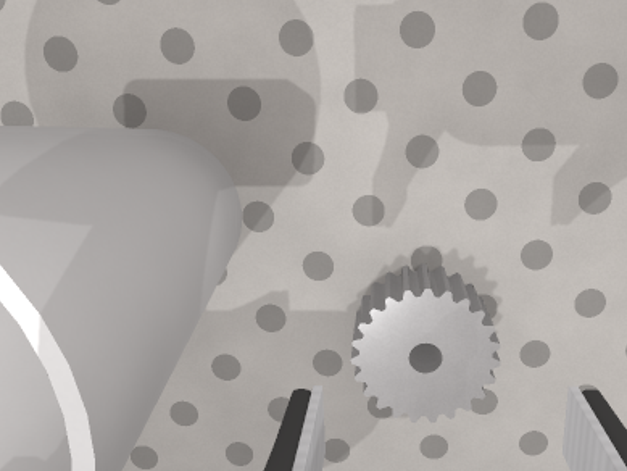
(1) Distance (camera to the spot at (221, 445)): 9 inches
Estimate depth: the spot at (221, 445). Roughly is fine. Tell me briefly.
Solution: Depth: 9 inches.
